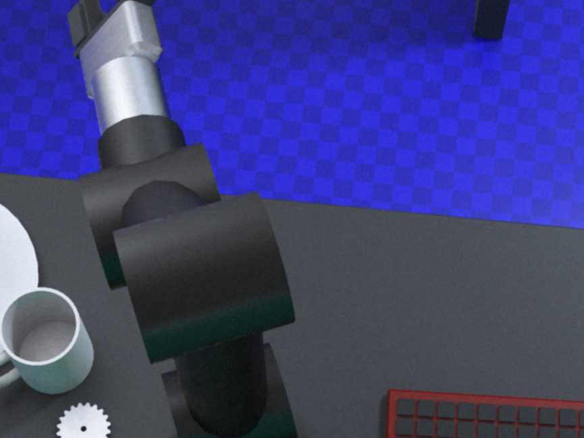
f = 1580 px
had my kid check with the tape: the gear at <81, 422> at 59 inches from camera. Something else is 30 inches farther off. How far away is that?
89 inches.
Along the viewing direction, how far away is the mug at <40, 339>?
60 inches.
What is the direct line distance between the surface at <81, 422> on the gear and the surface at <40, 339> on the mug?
4 inches.
